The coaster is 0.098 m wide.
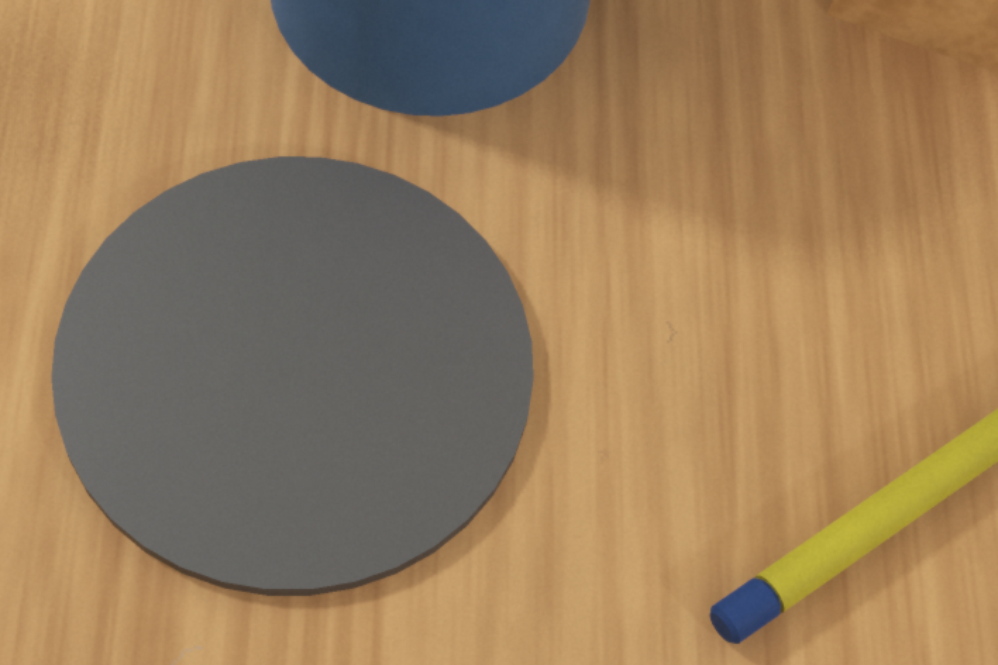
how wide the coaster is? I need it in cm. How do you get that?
Physical size = 9.8 cm, as given
So the width is 9.8 cm.
